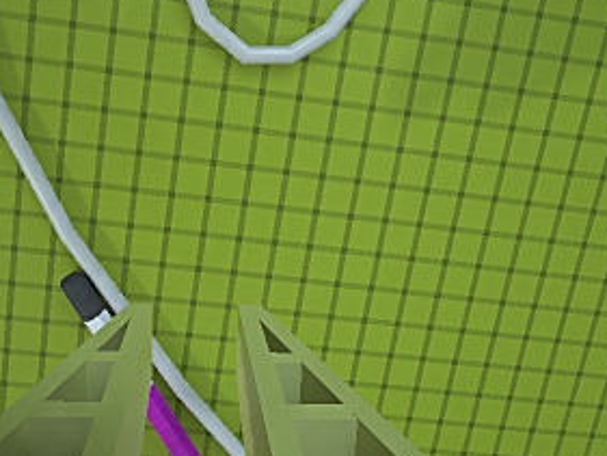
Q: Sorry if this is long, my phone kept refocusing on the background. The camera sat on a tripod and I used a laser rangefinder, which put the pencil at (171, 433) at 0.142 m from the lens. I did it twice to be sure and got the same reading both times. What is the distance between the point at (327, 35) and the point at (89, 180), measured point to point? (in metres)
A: Around 0.065 meters.
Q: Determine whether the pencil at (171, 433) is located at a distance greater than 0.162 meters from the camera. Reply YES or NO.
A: NO.
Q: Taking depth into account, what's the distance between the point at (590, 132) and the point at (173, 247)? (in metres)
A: Around 0.109 meters.
